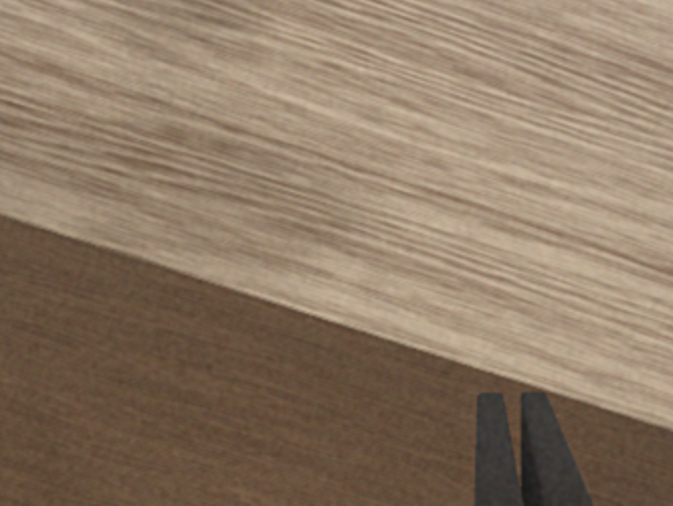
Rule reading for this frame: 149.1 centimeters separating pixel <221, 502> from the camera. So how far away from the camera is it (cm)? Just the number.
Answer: 149.1
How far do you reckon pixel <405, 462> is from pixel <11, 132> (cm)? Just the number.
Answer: 118
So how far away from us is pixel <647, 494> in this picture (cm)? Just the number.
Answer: 139.8
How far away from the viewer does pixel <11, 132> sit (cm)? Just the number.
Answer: 35.3
